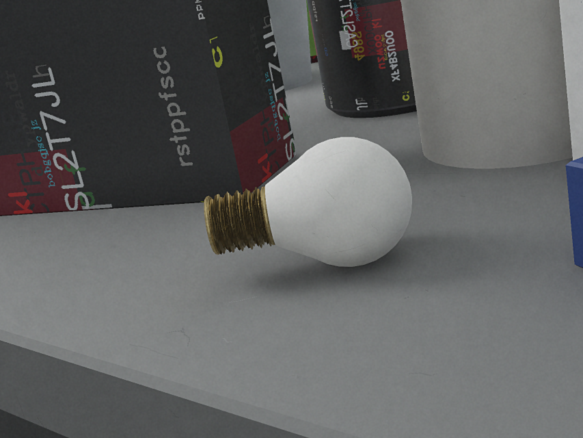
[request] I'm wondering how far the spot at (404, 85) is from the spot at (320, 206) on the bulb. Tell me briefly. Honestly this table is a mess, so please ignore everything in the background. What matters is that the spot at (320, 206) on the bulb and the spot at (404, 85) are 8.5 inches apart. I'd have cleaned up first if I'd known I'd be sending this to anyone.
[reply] I get 8.5 inches.
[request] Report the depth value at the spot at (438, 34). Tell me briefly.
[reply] 12.9 inches.
